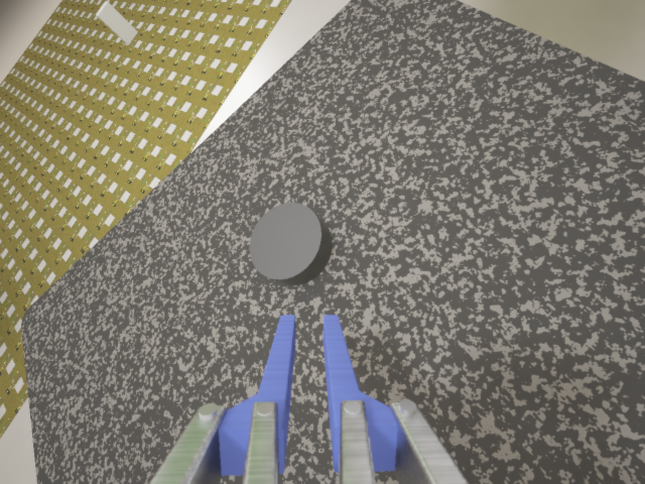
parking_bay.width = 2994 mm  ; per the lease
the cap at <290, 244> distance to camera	221 mm.
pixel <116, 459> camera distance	247 mm.
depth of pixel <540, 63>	216 mm.
